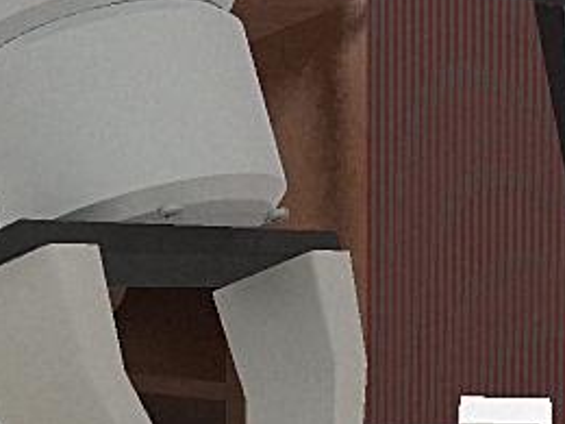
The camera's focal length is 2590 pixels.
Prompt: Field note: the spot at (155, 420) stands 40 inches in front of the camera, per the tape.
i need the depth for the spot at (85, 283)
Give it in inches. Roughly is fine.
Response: Approx. 14 inches

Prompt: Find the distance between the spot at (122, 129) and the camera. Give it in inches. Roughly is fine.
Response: Approx. 14 inches

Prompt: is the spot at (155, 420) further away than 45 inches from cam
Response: Nope

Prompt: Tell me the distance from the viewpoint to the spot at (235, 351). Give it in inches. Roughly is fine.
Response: Approx. 16 inches

